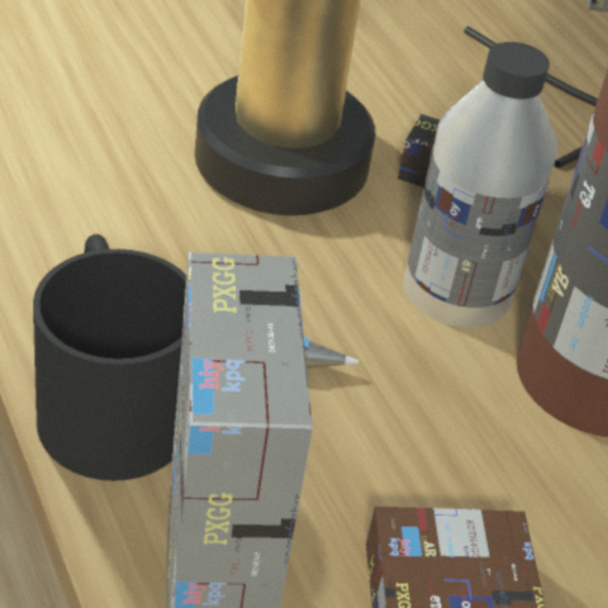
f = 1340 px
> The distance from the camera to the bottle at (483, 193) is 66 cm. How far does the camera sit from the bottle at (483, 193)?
66 cm
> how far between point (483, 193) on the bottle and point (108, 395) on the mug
~21 cm
